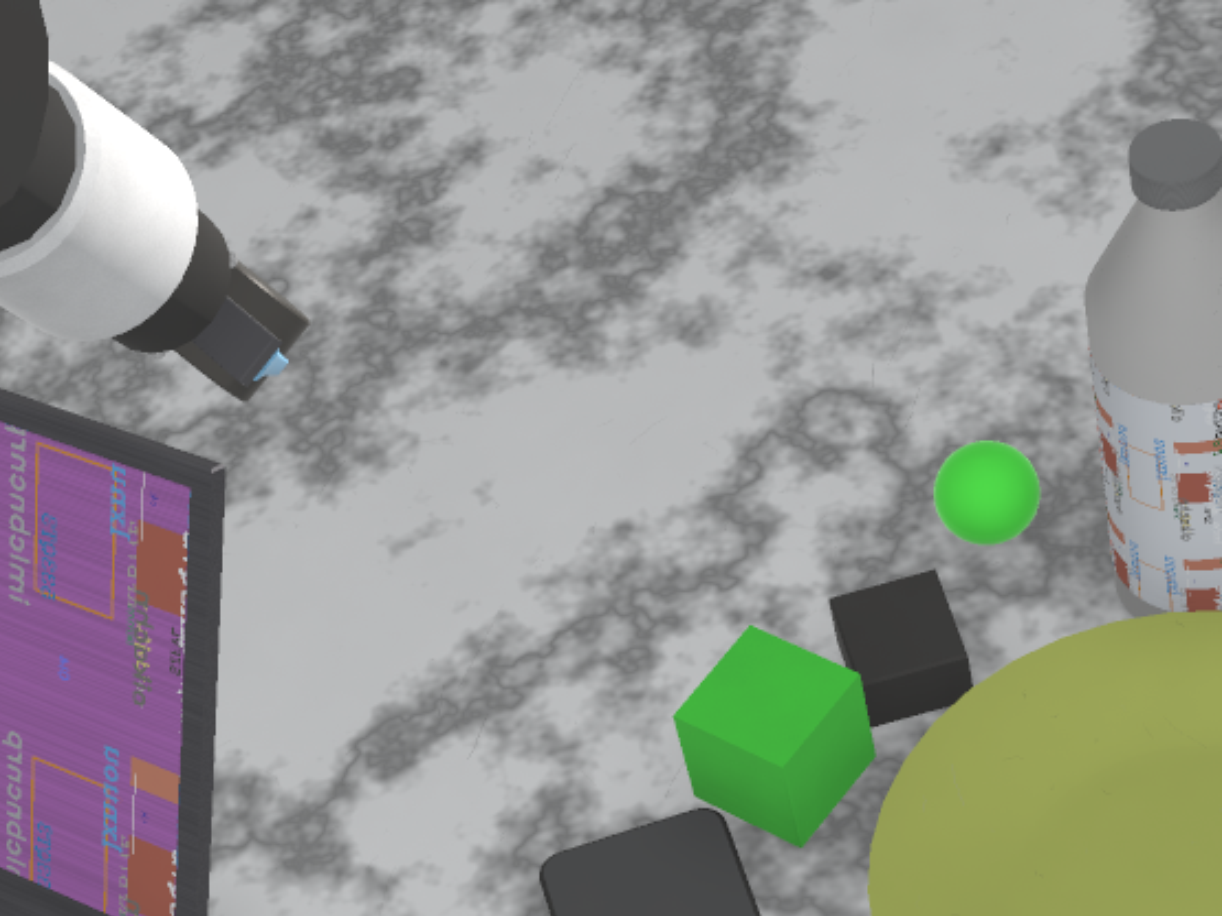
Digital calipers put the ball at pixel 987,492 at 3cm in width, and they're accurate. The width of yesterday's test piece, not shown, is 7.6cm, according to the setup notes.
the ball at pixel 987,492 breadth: 3cm
